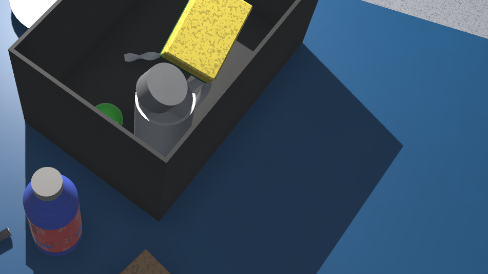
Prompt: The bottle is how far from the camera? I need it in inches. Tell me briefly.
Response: 31.4 inches from the camera.

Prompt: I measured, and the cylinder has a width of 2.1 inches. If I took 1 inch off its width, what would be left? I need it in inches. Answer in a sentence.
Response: That would be 1.1 inches.

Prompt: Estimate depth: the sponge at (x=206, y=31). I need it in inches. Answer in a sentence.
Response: That's 34.1 inches.

